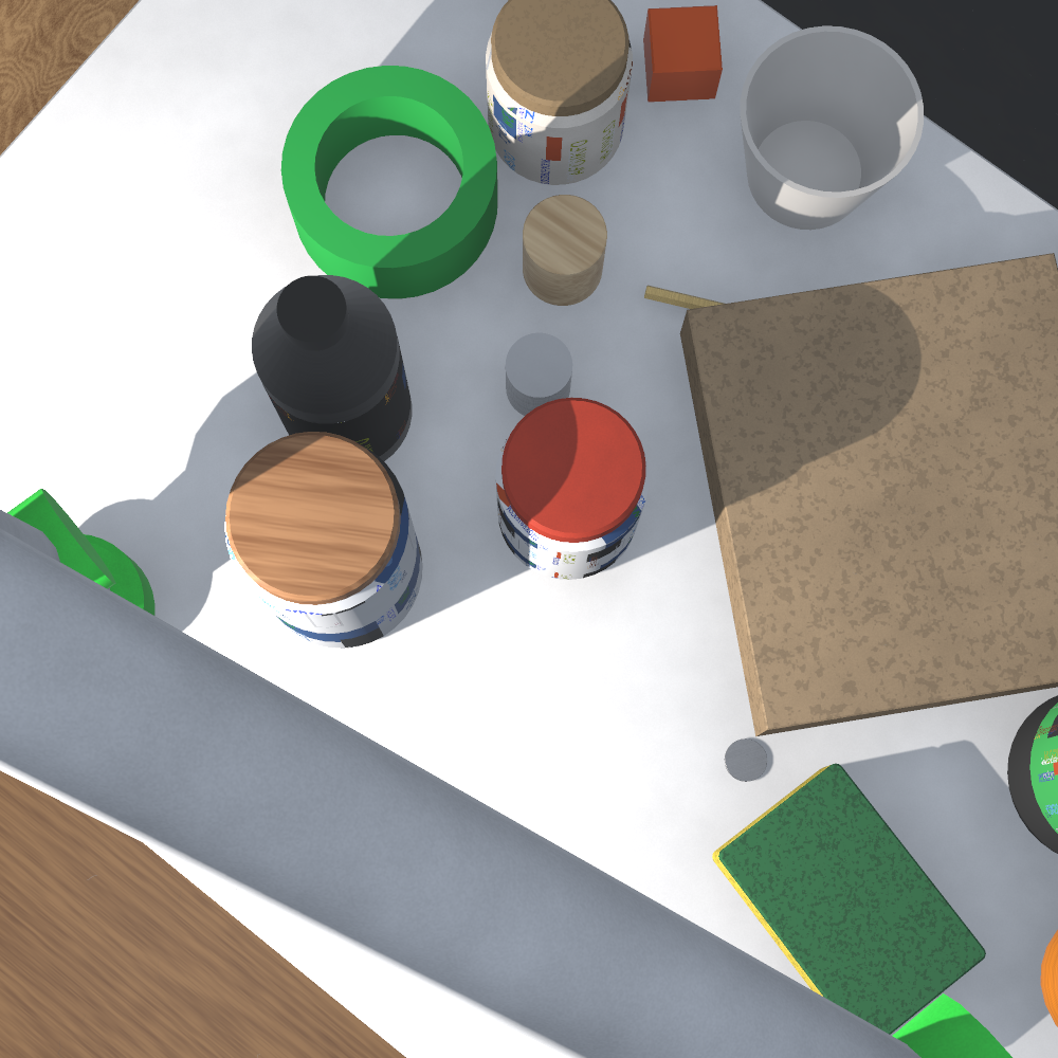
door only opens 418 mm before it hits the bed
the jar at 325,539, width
81 mm

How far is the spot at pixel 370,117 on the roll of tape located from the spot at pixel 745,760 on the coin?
387 mm

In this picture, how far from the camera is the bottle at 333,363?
772 mm

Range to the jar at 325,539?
757 mm

